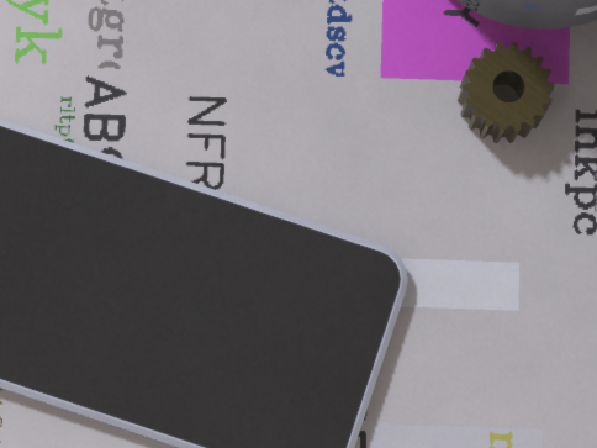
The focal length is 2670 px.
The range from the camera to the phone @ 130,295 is 719 millimeters.
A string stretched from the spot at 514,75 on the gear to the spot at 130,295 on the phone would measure 120 millimeters.
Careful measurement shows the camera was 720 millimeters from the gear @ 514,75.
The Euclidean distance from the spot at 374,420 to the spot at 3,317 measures 104 millimeters.
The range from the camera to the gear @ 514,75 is 720 millimeters.
